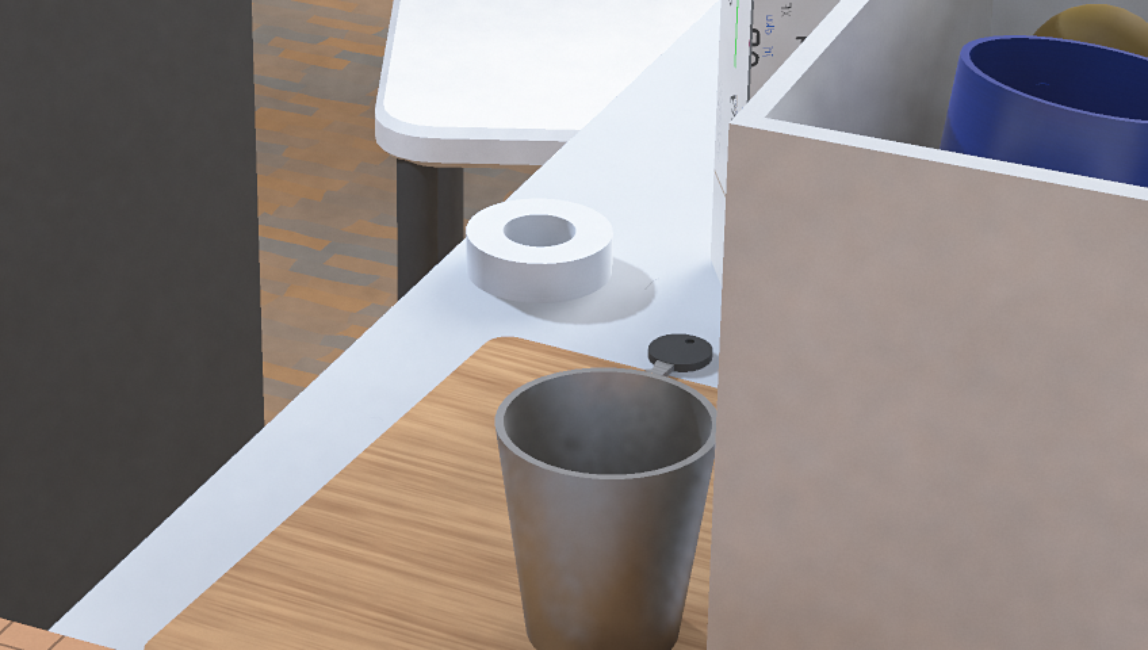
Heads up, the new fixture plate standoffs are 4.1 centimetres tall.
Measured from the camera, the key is 139.3 centimetres away.
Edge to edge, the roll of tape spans 6.3 centimetres.
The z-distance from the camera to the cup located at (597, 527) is 115.2 centimetres.
